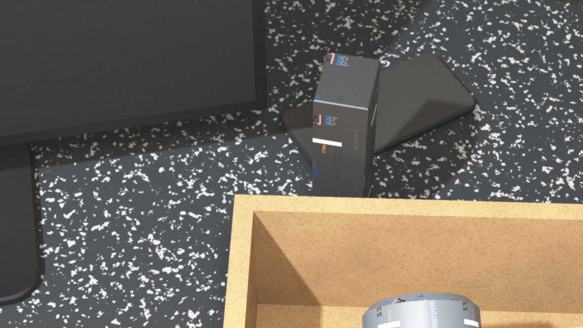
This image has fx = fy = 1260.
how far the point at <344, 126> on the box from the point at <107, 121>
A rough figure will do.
20 cm

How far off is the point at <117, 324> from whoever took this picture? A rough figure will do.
95 cm

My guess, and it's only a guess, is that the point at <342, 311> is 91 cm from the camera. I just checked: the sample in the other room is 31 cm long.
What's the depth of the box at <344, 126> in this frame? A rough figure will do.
85 cm

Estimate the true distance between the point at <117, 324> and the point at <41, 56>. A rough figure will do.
21 cm

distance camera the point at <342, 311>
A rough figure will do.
95 cm

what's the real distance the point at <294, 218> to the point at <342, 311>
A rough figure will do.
11 cm

